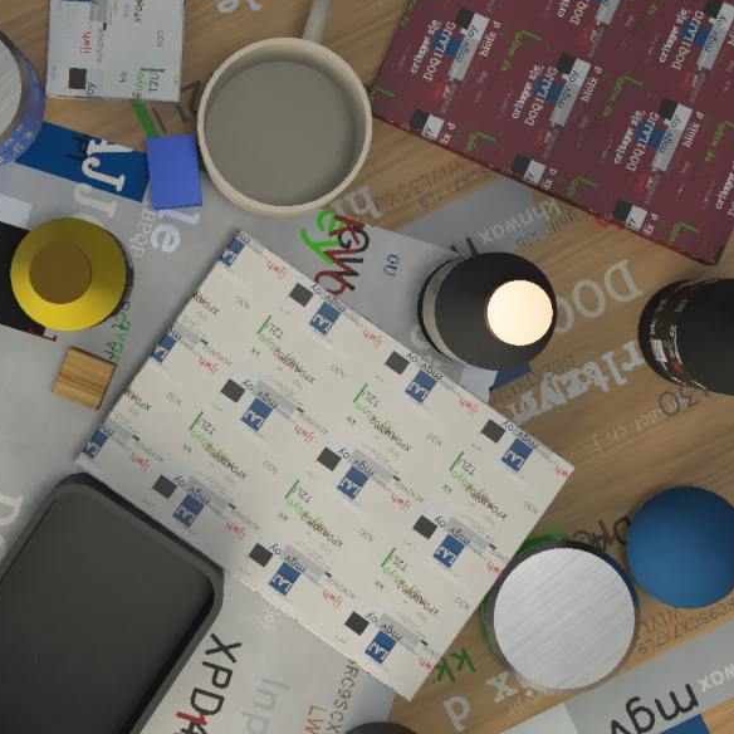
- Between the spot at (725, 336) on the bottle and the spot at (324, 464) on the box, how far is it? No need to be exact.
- About 24cm.
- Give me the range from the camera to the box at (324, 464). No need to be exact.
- About 129cm.
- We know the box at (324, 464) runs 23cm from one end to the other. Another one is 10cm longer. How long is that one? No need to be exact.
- 33cm.
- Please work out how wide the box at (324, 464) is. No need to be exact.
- About 16cm.
